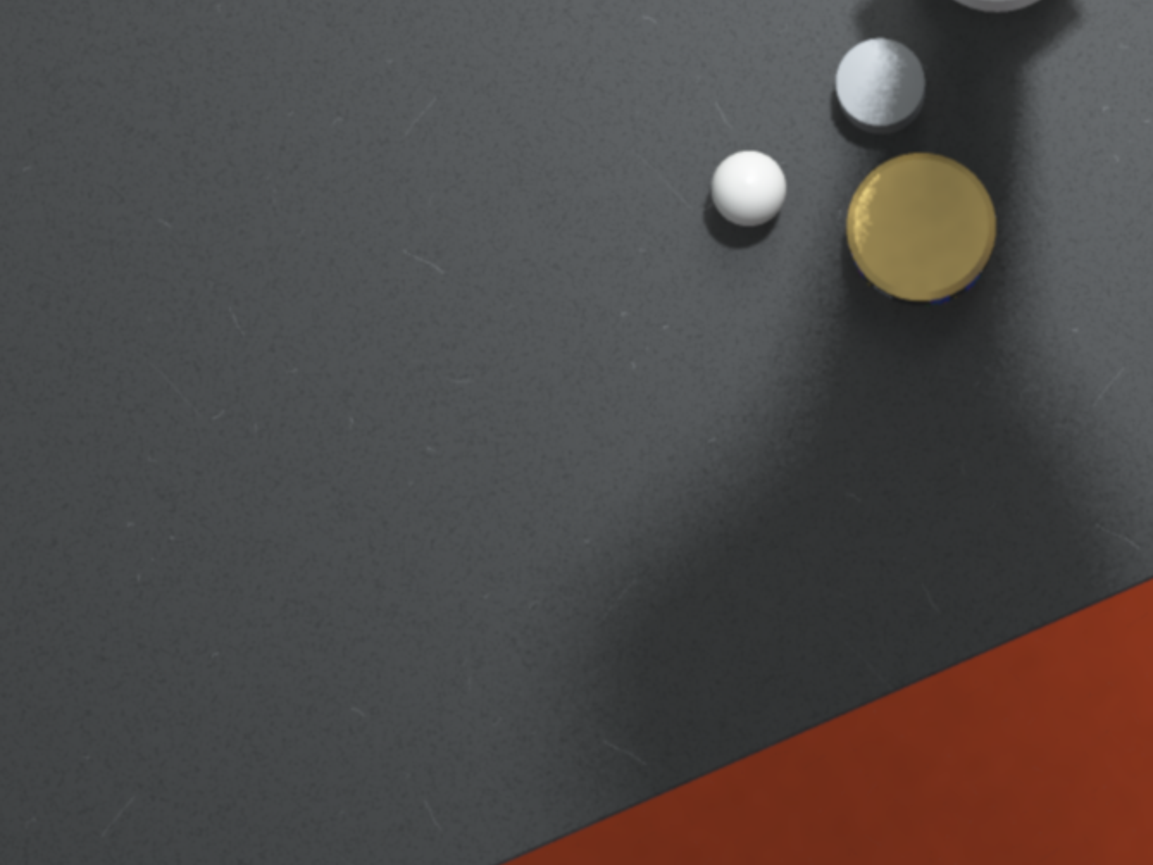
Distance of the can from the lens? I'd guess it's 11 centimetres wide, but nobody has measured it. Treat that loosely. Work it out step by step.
Actual size ~ 8.4 cm
Endpoints: (847, 230), (995, 230)
Size in pixels = 995 - 847 = 148 px
Focal length ~ 2690 px
Distance = focal length * actual size / size in pixels = 2690 * 8.4 / 148 = 152.7 cm
